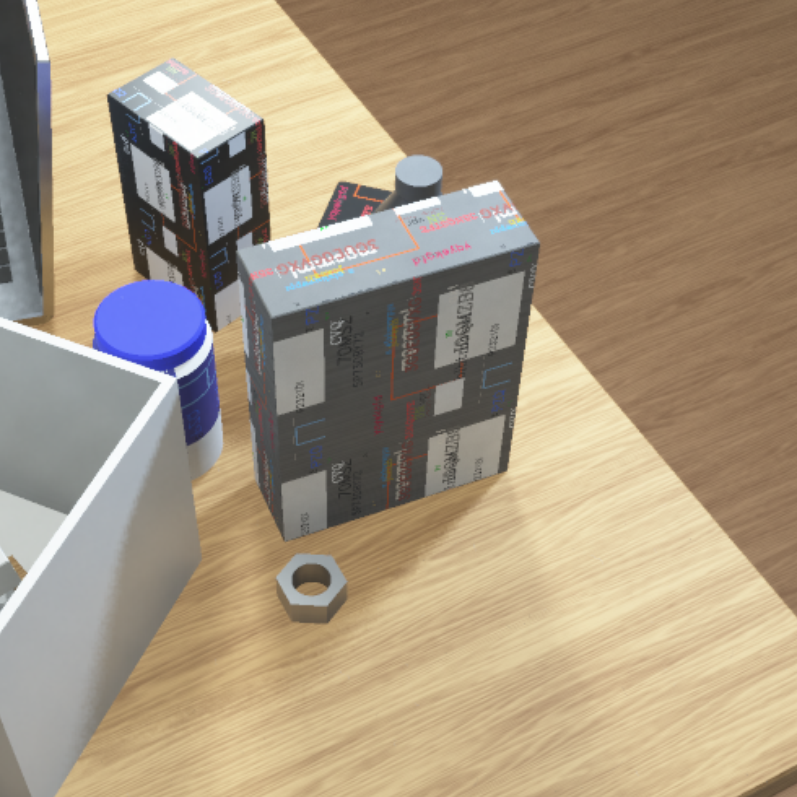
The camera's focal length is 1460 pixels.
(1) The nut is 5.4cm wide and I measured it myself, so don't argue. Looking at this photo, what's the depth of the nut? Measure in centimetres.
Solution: roughly 117.7cm
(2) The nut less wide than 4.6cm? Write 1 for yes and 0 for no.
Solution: 0
